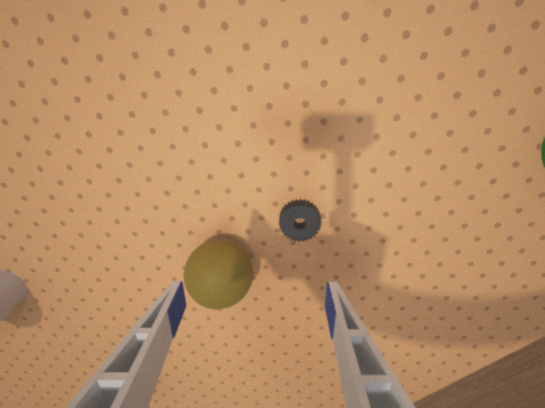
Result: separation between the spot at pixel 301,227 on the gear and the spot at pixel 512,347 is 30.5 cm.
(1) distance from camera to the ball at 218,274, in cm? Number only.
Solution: 25.2
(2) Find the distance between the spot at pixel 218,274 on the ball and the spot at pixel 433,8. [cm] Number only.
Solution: 26.5
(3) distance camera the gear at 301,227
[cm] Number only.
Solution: 28.3
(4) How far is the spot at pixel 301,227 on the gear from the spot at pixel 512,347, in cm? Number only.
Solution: 30.5
